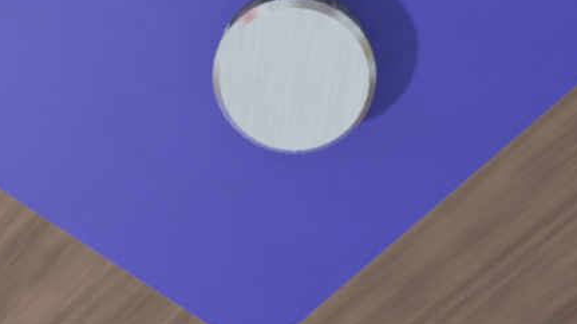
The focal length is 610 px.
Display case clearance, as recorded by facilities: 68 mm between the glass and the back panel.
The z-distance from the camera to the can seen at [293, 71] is 311 mm.
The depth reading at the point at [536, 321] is 432 mm.
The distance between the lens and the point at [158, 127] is 364 mm.
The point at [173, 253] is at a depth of 405 mm.
